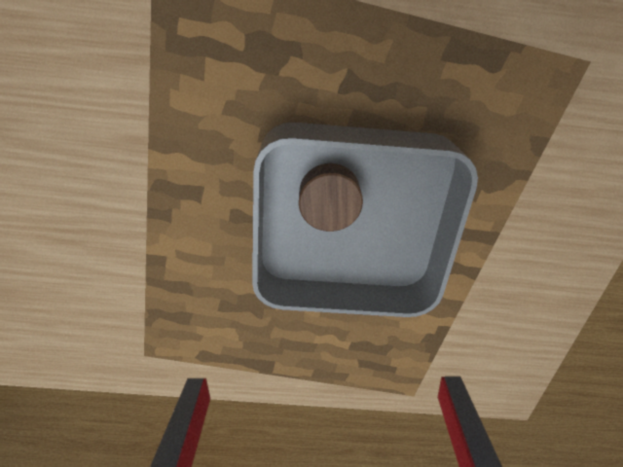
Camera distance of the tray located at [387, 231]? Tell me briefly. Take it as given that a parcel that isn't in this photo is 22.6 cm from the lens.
About 29.2 cm from the camera.
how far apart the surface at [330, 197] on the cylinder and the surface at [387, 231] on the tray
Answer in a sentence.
They're about 6 cm apart.
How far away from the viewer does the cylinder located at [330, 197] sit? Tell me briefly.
25.6 cm or so.
